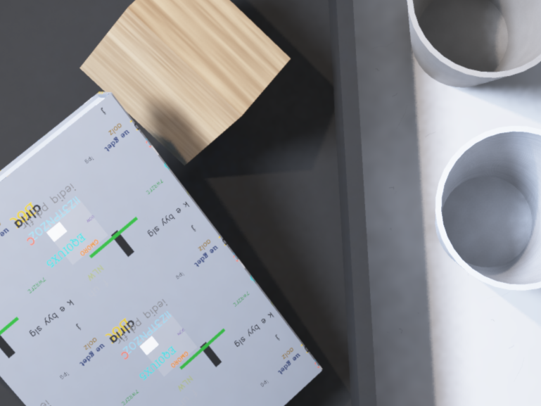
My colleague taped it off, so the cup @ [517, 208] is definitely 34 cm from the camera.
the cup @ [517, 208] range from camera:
34 cm
